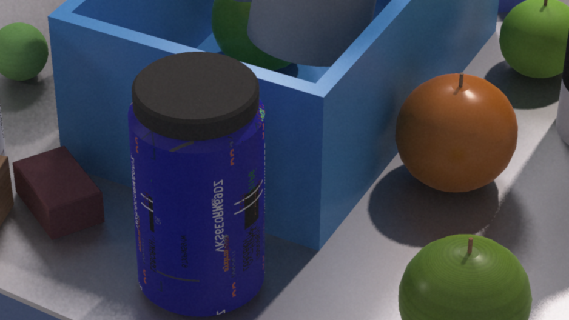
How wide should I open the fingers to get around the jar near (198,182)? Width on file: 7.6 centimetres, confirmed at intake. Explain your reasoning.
True size = 7.6 cm (from the question)
No estimate is needed, so the answer is 7.6 cm.
